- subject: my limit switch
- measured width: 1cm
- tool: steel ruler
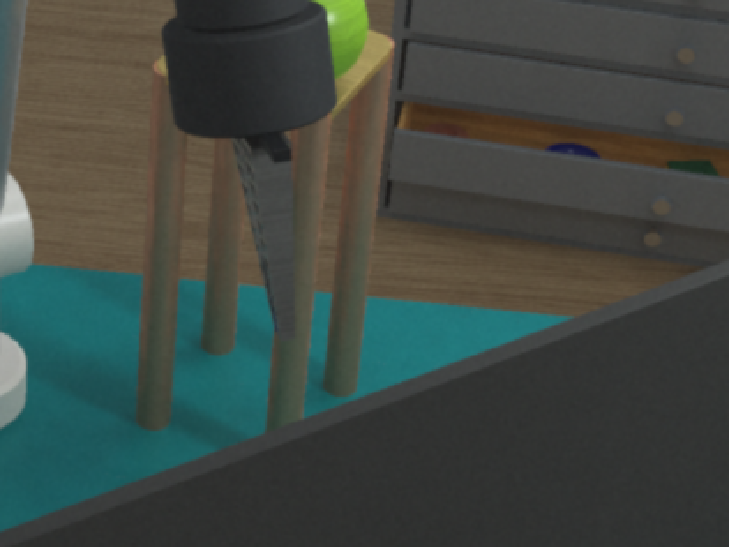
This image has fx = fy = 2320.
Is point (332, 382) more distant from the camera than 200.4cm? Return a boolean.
False
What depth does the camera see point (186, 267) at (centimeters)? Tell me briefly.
Maybe 329.7cm.
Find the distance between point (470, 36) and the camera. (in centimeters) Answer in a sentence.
It's roughly 325.3cm from the lens.
